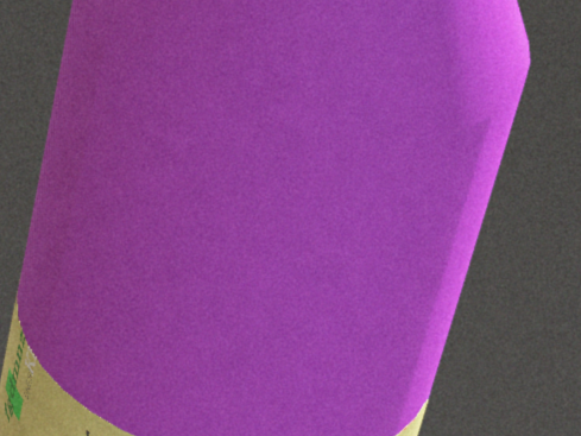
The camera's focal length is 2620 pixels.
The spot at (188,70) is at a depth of 46.8 centimeters.
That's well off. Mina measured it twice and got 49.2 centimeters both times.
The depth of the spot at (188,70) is 49.2 centimeters.
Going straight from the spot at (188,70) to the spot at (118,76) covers 1.7 centimeters.
